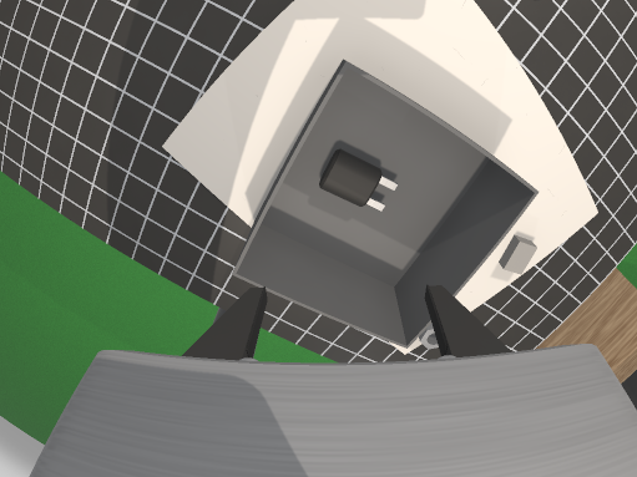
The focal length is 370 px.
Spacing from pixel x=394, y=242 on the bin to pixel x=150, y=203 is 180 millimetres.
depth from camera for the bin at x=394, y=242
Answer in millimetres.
253 millimetres.
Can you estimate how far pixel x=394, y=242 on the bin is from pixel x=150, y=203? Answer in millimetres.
Based on your figure, 180 millimetres.
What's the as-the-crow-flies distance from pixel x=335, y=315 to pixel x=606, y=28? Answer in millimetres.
It comes to 272 millimetres.
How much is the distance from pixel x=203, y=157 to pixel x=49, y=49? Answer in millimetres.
153 millimetres
